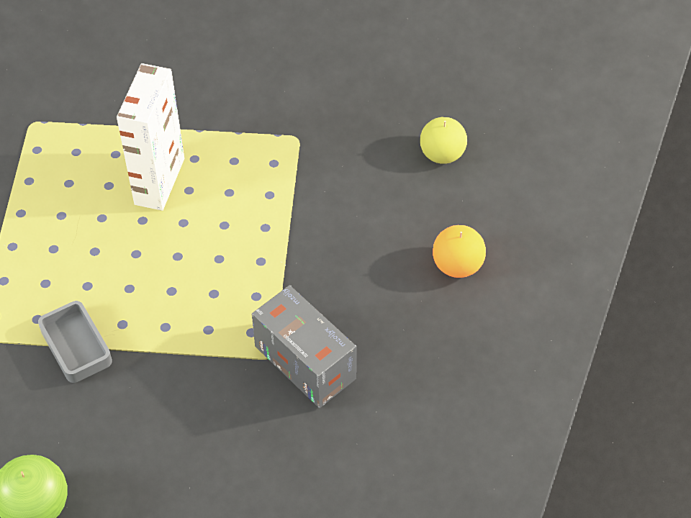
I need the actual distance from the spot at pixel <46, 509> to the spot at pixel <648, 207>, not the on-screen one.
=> The straight-line distance between the spot at pixel <46, 509> and the spot at pixel <648, 207> is 5.5 feet.
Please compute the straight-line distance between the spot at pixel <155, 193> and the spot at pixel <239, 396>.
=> The Euclidean distance from the spot at pixel <155, 193> to the spot at pixel <239, 396> measures 1 foot.
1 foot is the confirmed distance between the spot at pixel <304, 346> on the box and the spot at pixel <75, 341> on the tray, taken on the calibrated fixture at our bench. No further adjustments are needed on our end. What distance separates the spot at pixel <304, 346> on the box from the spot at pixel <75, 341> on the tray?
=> The Euclidean distance from the spot at pixel <304, 346> on the box to the spot at pixel <75, 341> on the tray measures 1 foot.
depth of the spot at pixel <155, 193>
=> The depth of the spot at pixel <155, 193> is 6.3 feet.
